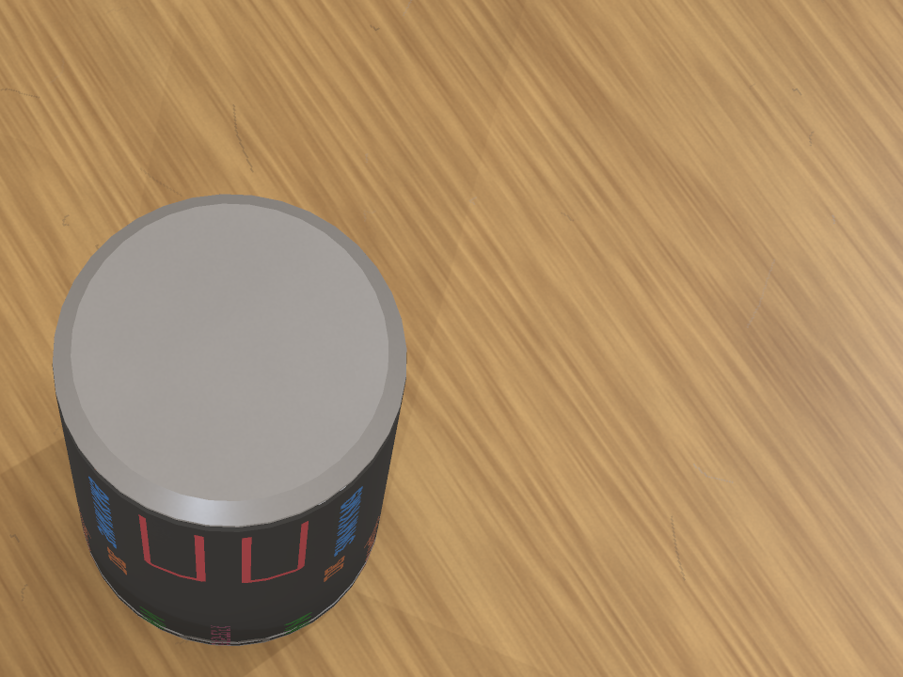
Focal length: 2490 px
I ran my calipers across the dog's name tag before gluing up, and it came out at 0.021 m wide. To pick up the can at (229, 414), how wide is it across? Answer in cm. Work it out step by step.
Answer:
Distance from the camera ≈ 51.7 cm
Opposite edges: (55, 386), (391, 450)
Size in the image = √((391 − 55)² + (450 − 386)²) = 342 px
Real size = distance from the camera × size in the image / focal length = 51.7 × 342 / 2490 = 7.1 cm
